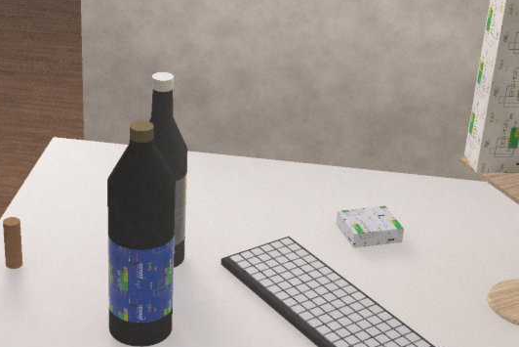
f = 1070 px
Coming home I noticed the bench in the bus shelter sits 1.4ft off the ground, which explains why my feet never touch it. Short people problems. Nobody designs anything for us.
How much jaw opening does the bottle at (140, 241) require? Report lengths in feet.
0.3
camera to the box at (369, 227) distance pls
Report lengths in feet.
5.6
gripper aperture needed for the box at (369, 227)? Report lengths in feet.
0.3
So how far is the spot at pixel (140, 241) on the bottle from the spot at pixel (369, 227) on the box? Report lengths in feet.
1.6
